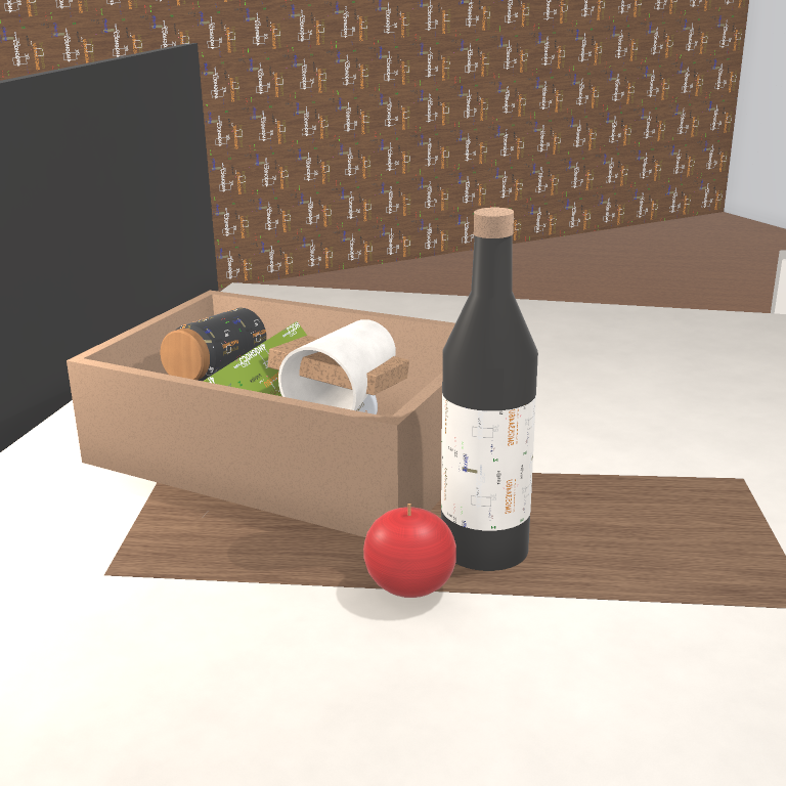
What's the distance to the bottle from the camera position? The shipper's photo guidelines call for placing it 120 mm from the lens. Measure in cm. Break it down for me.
Real size ≈ 30.5 cm
Endpoints: (488, 570), (491, 208)
Size in pixels = √((491 − 488)² + (570 − 208)²) = 362 px
Focal length ≈ 990 px
Distance = focal length × real size ÷ size in pixels = 990 × 30.5 ÷ 362 = 83.4 cm
